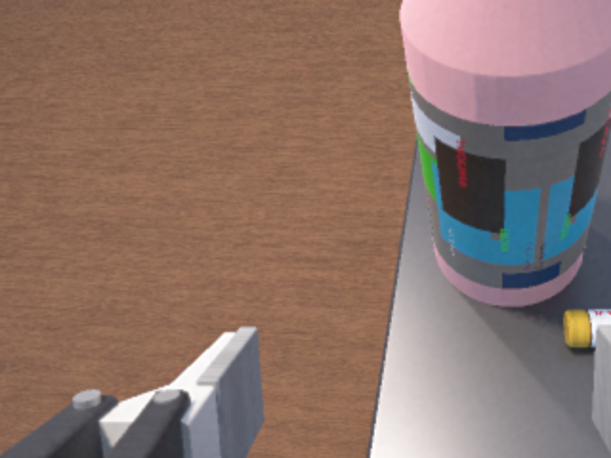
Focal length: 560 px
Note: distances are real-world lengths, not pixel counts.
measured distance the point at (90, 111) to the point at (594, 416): 171.4 centimeters
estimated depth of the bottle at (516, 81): 14.1 centimeters
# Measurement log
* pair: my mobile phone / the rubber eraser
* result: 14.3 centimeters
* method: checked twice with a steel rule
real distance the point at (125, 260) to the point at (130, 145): 37.3 centimeters
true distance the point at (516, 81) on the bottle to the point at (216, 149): 134.2 centimeters
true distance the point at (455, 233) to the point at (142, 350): 102.4 centimeters
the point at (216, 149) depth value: 144.8 centimeters
